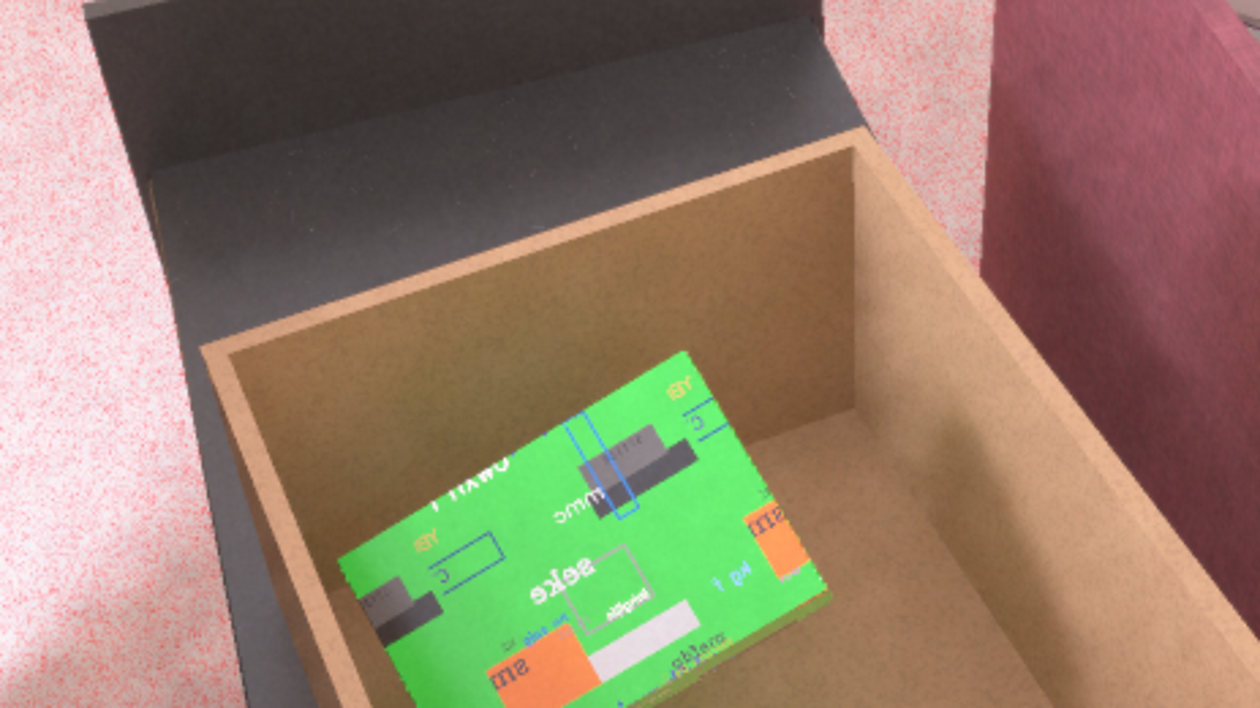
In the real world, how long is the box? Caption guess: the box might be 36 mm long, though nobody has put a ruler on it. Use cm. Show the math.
Depth ~ 118.8 cm
Opposite edges: (407, 686), (757, 476)
Size in the image = sqrt((757 - 407)**2 + (686 - 476)**2) = 408 px
Focal length ~ 2280 px
Physical size = depth * size in the image / focal length = 118.8 * 408 / 2280 = 21.3 cm
